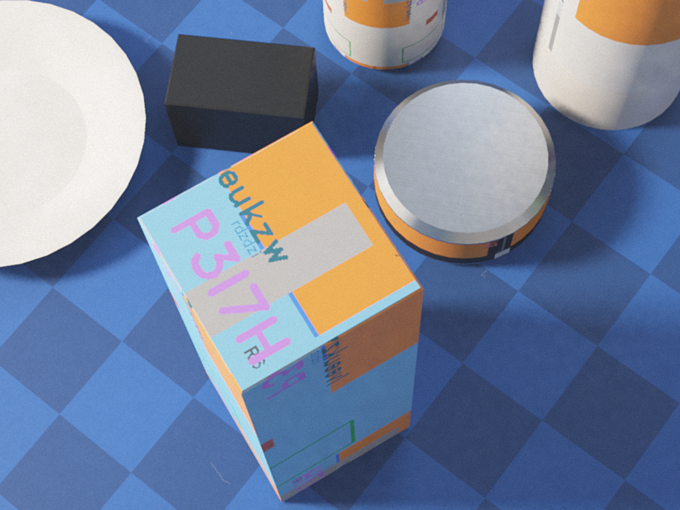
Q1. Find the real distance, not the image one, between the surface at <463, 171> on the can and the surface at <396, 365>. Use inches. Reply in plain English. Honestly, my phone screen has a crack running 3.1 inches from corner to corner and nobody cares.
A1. The vector from the surface at <463, 171> on the can to the surface at <396, 365> has a length of 5.9 inches.

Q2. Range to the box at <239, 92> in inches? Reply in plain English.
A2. Seen from the camera, the box at <239, 92> lies at a depth of 24.4 inches.

